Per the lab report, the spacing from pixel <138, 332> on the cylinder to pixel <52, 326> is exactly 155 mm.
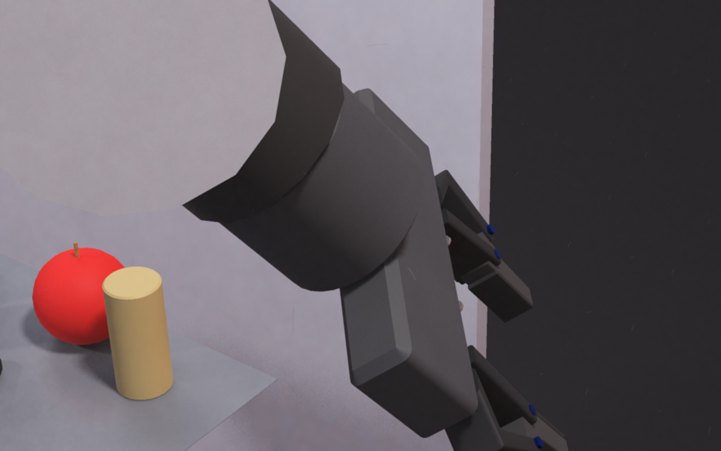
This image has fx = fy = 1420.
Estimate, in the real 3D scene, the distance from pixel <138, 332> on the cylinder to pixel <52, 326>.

155 mm

